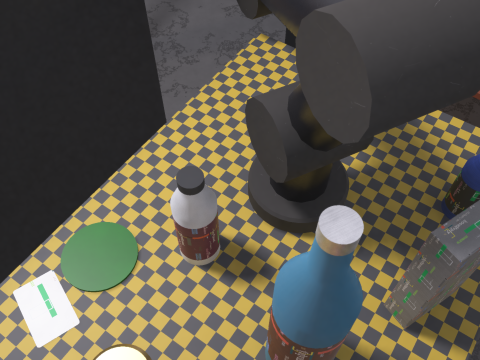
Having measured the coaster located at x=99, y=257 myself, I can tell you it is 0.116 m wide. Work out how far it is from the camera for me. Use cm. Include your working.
Physical size ≈ 11.6 cm, as given
Endpoints: (66, 279), (132, 234)
Size in the image = √((132 − 66)² + (279 − 234)²) = 80 px
Focal length ≈ 490 px
Depth = focal length × physical size ÷ size in the image = 490 × 11.6 ÷ 80 = 71.0 cm
